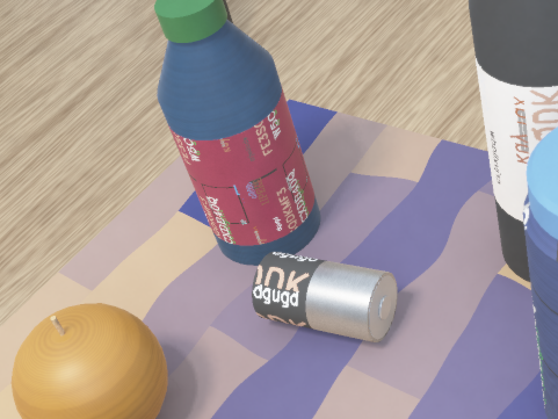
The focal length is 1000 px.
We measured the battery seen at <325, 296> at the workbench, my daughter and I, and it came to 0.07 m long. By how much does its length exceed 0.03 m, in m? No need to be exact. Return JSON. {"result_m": 0.04}
